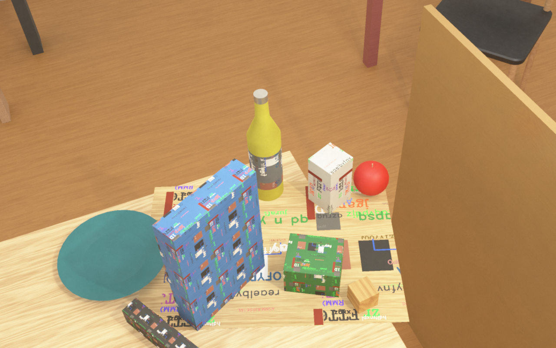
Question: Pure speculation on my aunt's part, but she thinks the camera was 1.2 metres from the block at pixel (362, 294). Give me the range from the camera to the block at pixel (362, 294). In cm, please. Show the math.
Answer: True size: about 5.8 cm
Endpoints: (350, 301), (375, 288)
Size in pixels = sqrt((375 - 350)^2 + (301 - 288)^2) = 28 px
Focal length: about 630 px
Distance from the camera = focal length * true size / size in pixels = 630 * 5.8 / 28 = 130.5 cm
